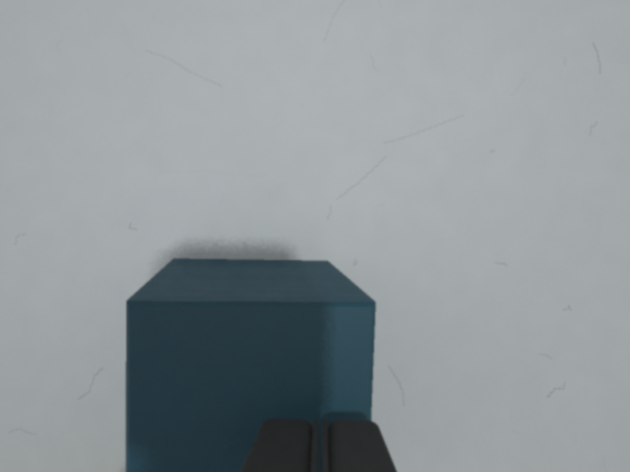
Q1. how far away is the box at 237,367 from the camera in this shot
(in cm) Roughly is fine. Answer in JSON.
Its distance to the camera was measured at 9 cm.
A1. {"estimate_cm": 9}

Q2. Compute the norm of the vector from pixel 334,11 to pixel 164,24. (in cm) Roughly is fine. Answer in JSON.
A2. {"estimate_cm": 4}

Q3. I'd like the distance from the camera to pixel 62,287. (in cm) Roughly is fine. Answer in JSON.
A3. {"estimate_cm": 14}

